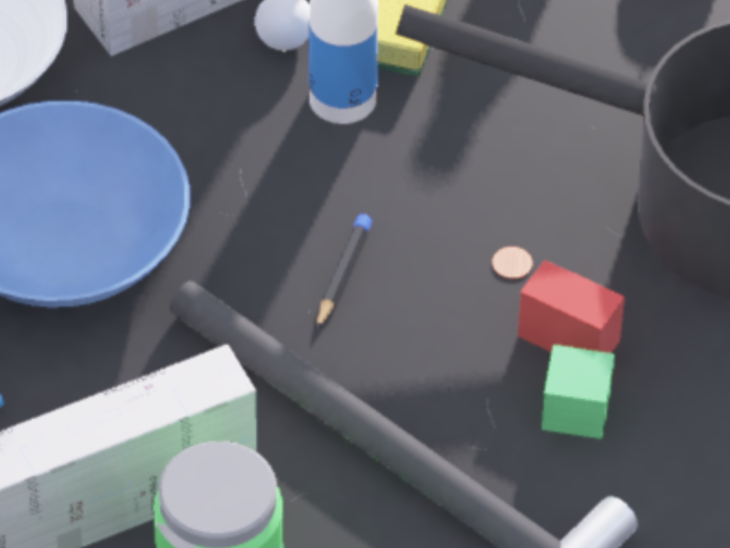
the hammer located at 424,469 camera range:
223 cm
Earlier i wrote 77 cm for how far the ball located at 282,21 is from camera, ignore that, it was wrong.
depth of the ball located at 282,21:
245 cm
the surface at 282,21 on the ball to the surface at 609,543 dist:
47 cm
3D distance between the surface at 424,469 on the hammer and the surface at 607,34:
41 cm
